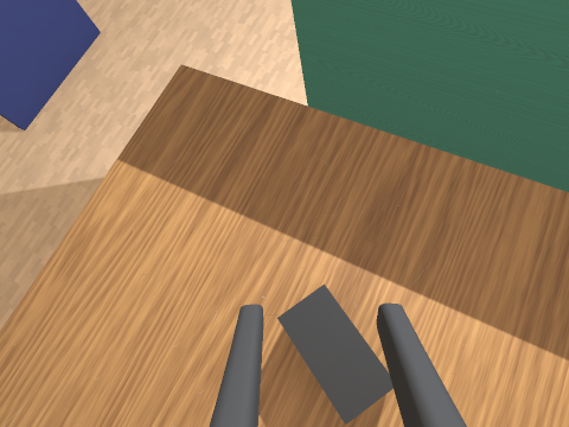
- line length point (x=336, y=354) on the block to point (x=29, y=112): 60.1 inches
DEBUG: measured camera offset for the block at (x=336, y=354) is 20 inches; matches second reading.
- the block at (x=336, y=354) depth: 20 inches
